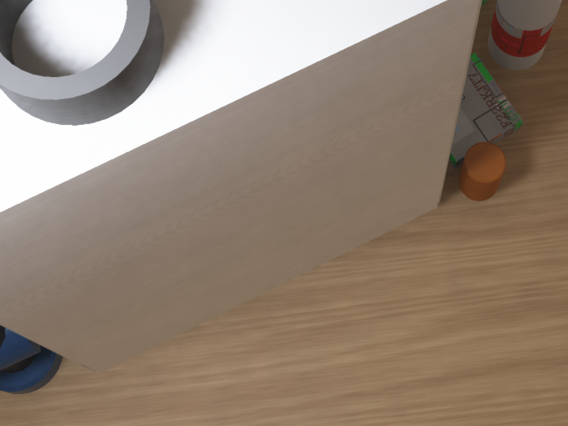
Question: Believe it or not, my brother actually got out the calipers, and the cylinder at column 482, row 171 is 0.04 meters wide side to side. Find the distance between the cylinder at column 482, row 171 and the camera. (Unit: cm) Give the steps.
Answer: Actual size ≈ 4.0 cm (from the question)
Opposite edges: (462, 165), (501, 178)
Apparent size = sqrt((501 - 462)^2 + (178 - 165)^2) = 41 px
Focal length ≈ 1290 px
Distance from the camera = focal length * actual size / apparent size = 1290 * 4.0 / 41 = 125.9 cm
